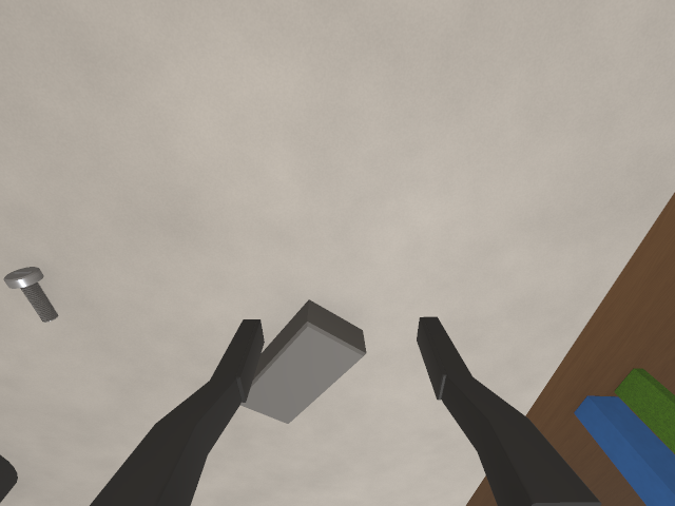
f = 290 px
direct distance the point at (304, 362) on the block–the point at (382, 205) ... 8 cm.
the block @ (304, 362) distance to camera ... 14 cm.
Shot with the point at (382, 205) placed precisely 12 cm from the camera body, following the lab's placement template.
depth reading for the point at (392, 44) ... 9 cm.
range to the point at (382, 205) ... 12 cm.
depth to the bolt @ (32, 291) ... 13 cm.
